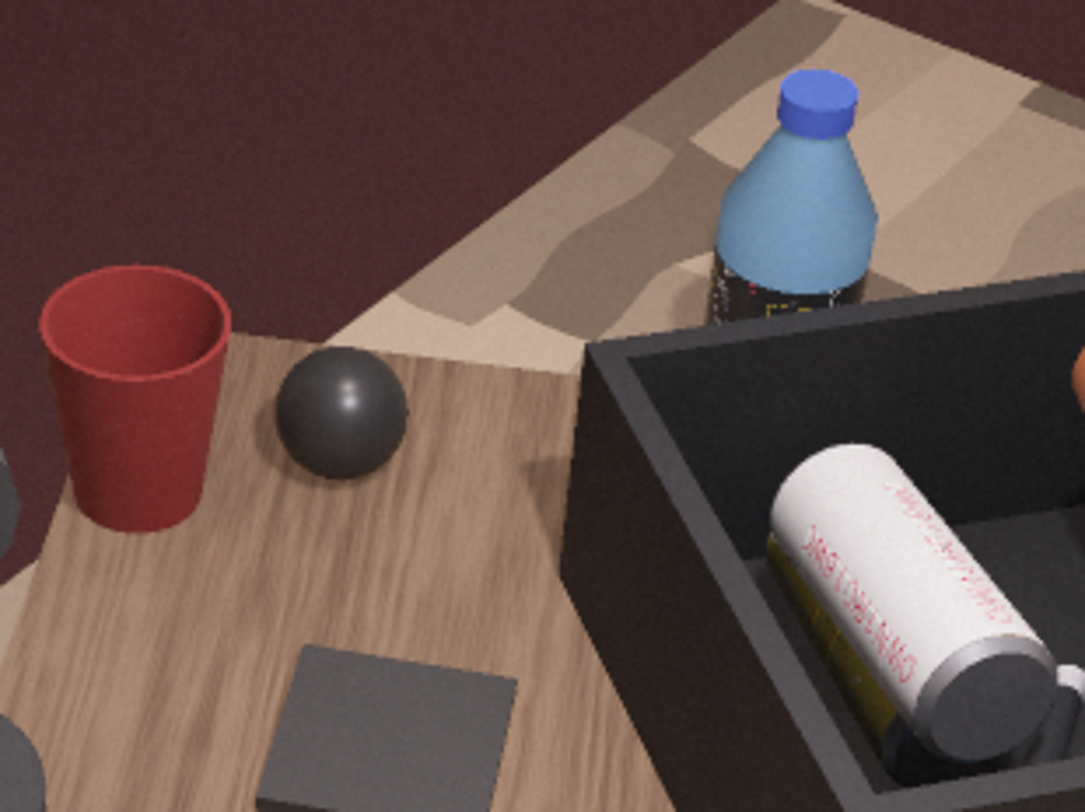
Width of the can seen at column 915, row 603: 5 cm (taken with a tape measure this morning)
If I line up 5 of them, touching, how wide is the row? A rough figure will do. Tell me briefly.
Going by the figure you gave, it's 25 cm.

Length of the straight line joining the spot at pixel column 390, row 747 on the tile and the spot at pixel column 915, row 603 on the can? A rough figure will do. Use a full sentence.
The segment joining the spot at pixel column 390, row 747 on the tile and the spot at pixel column 915, row 603 on the can has a length of 21 cm.

